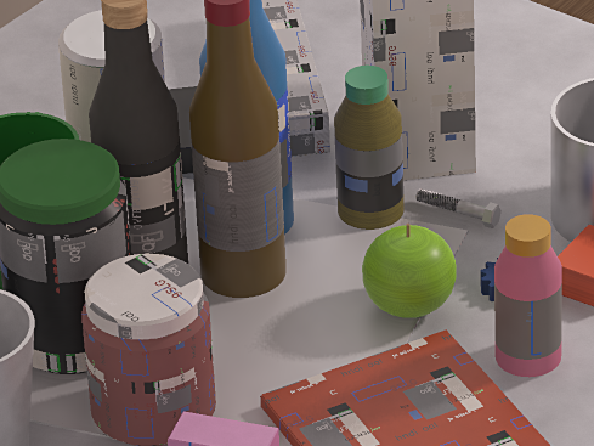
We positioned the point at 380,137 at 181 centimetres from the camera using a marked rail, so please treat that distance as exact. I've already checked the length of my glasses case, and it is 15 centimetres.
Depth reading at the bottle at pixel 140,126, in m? 1.74
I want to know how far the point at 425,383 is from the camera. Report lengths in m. 1.72
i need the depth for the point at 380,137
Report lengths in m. 1.81
